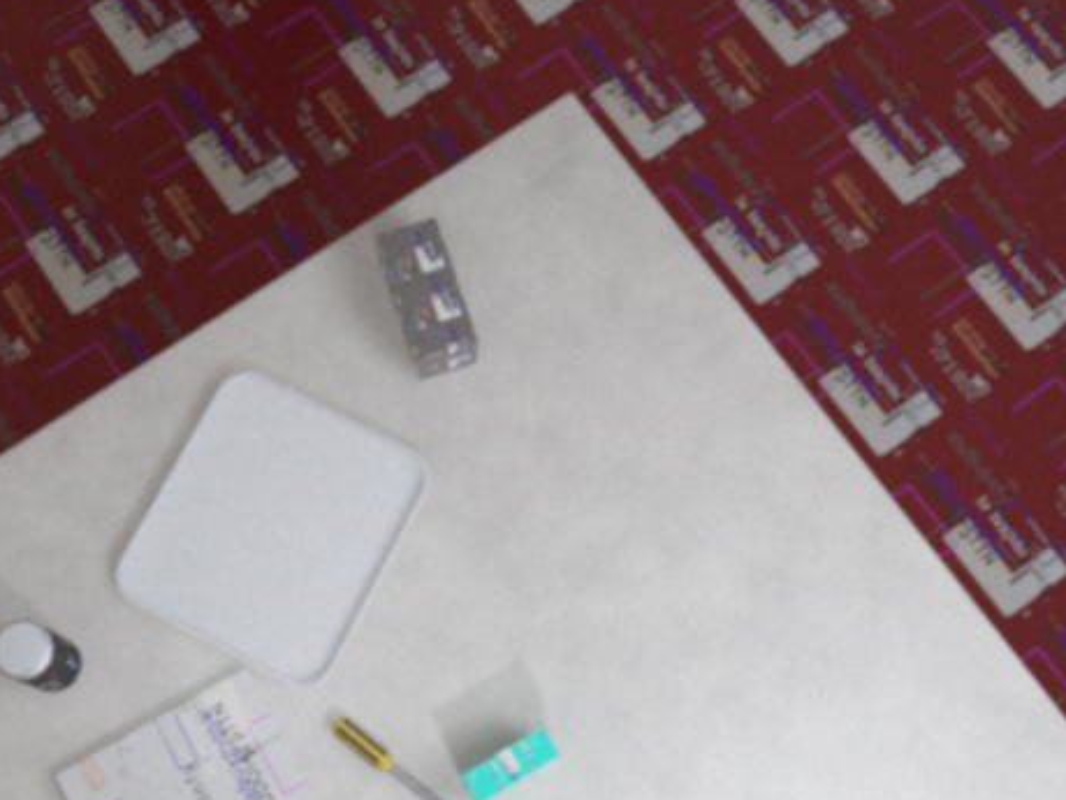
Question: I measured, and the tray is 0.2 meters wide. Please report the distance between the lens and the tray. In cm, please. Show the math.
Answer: Actual span = 20.0 cm (from the question)
Opposite edges: (169, 473), (378, 583)
Apparent span = sqrt((378 - 169)^2 + (583 - 473)^2) = 236 px
Focal length ≈ 1550 px
Distance from the camera = focal length * actual span / apparent span = 1550 * 20.0 / 236 = 131.4 cm
